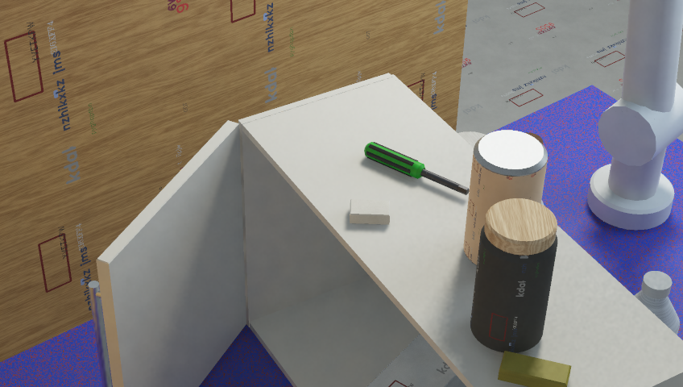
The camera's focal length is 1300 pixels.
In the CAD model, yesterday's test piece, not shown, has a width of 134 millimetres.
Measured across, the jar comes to 63 millimetres.
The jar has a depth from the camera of 1065 millimetres.
